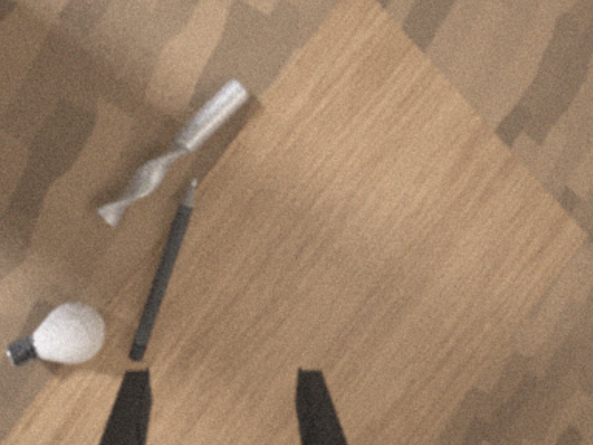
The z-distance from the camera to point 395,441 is 32 centimeters.
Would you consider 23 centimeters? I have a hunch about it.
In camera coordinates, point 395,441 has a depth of 32 centimeters.
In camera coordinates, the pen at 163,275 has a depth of 23 centimeters.
